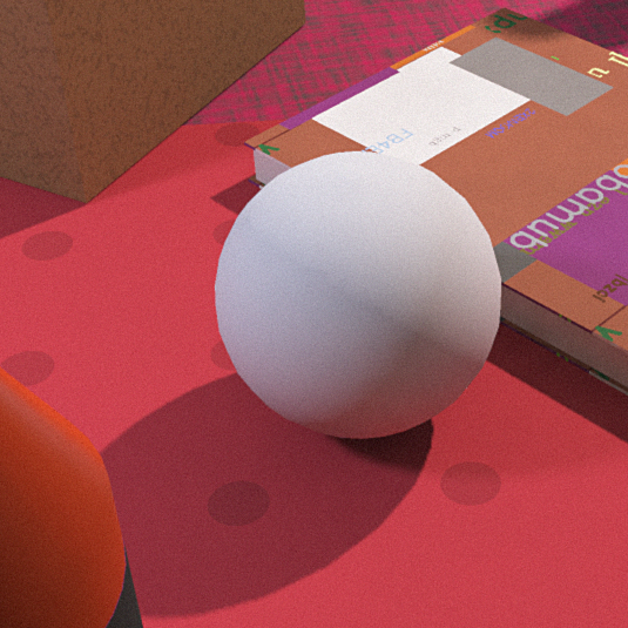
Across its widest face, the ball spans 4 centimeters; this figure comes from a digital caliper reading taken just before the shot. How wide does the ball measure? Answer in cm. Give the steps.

Actual span = 4.0 cm (your figure)
No estimate is needed, so the answer is 4.0 cm.
